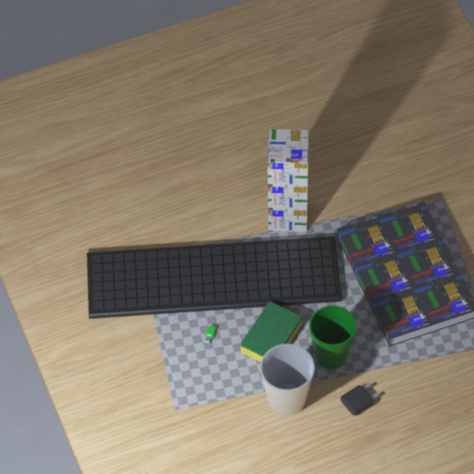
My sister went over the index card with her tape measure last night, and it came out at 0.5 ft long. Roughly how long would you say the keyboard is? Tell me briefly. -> The longest visible dimension of the keyboard is 1.4 ft.
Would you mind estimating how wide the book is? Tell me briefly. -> The width across the book works out to 0.6 ft.
